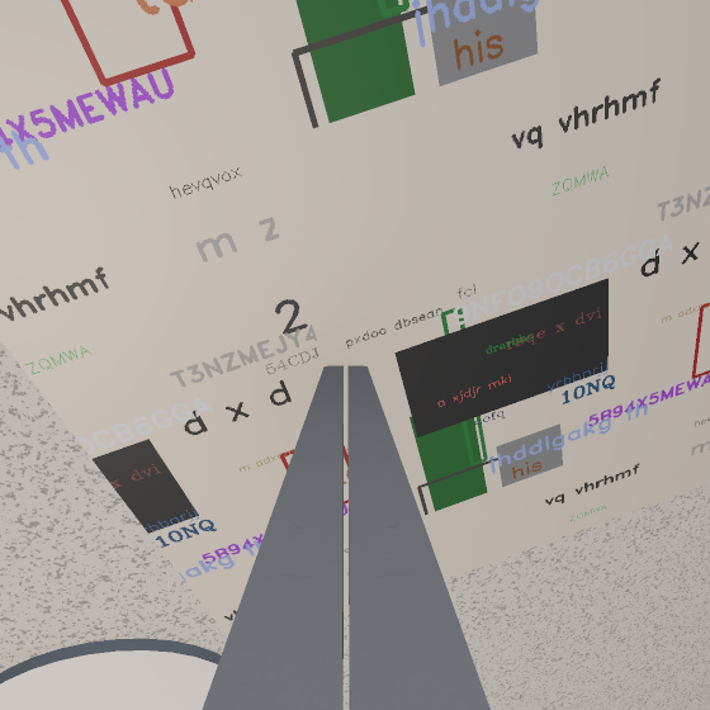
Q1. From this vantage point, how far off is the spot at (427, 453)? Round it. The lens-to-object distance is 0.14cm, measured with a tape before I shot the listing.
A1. I think there's been a mix-up: it looks like 17cm, not 0.14cm.

